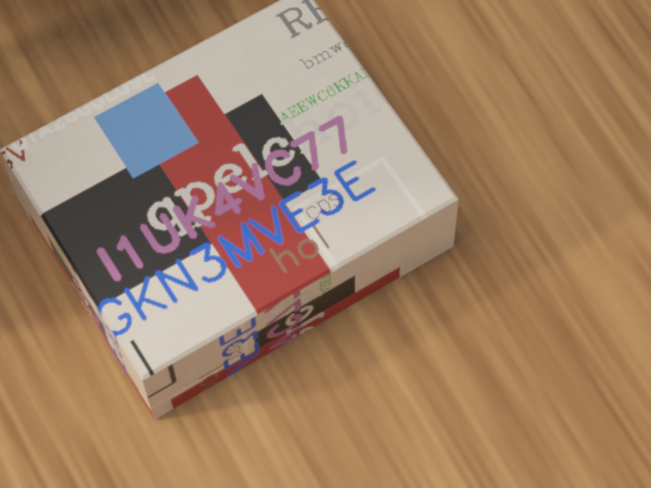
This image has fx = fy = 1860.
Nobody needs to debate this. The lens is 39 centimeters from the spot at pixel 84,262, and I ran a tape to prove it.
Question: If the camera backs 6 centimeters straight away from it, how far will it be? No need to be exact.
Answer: That would be 45 centimeters.

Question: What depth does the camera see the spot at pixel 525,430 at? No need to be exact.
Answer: It's 40 centimeters away.

